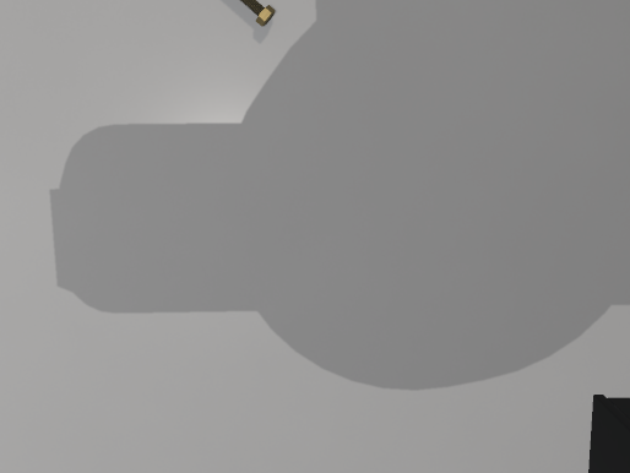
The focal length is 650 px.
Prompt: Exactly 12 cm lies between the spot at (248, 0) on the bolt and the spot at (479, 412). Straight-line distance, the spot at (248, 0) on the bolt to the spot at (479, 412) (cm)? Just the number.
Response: 12

